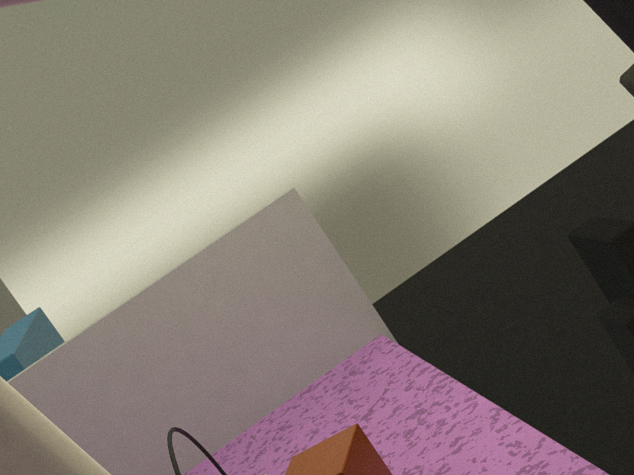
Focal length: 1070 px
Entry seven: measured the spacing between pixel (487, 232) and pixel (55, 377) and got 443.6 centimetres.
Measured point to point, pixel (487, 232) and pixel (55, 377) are 443.6 centimetres apart.
